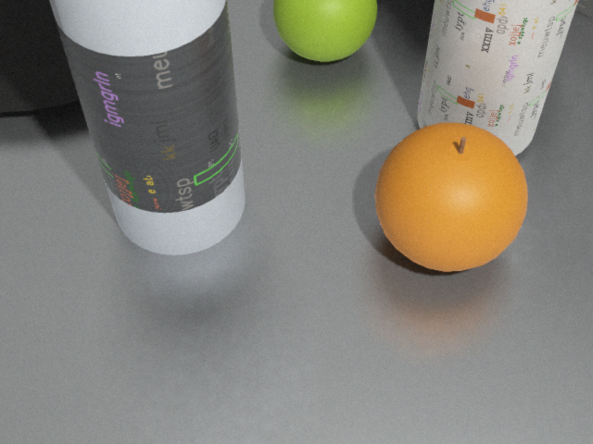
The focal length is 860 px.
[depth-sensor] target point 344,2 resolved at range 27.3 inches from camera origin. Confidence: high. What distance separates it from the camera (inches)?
27.3 inches
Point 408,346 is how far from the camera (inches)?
23.3 inches
